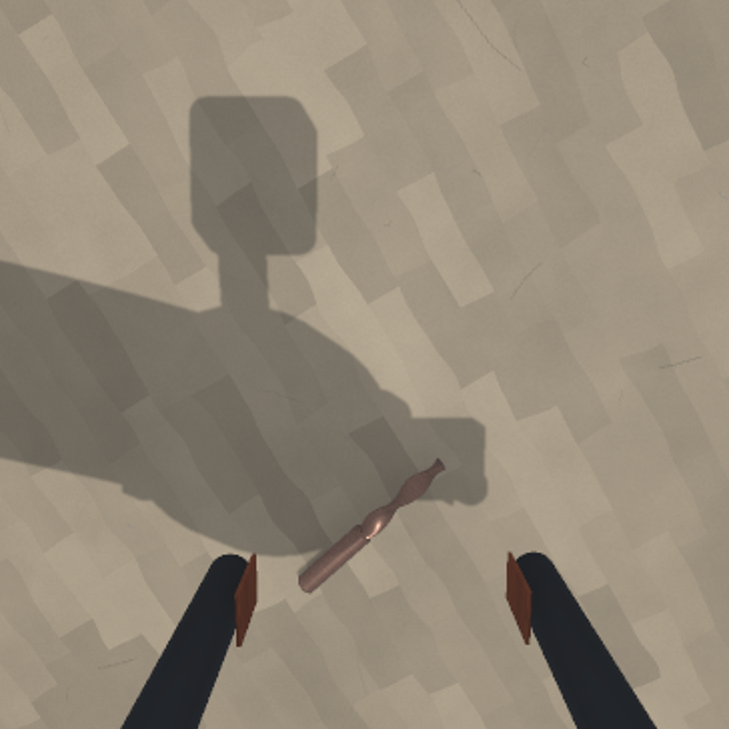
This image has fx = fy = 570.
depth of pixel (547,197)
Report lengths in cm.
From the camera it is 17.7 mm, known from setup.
17.7 mm can't be right. It looks like about 17.7cm.

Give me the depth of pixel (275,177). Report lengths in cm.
17.9cm.

